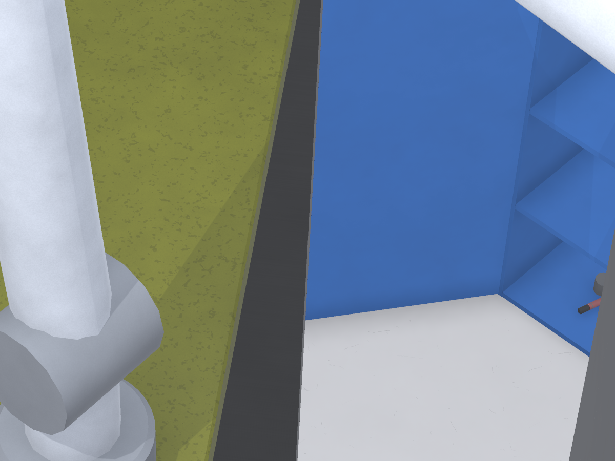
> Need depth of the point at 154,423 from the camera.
4.4ft
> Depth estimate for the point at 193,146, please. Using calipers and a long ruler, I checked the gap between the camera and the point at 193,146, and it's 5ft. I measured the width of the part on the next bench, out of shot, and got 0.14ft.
5ft
